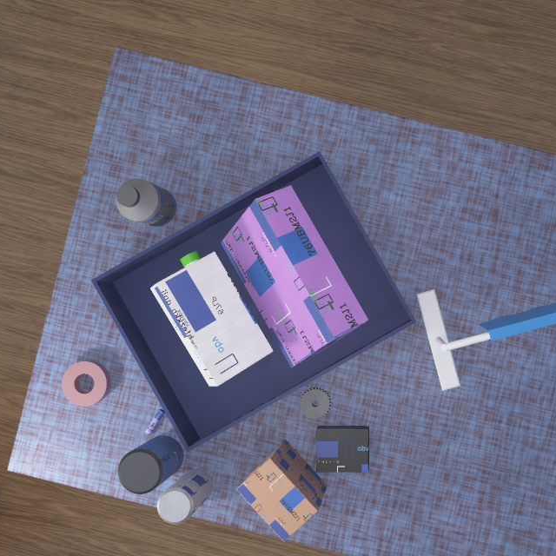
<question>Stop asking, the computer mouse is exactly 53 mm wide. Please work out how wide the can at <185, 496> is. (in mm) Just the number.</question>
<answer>50</answer>
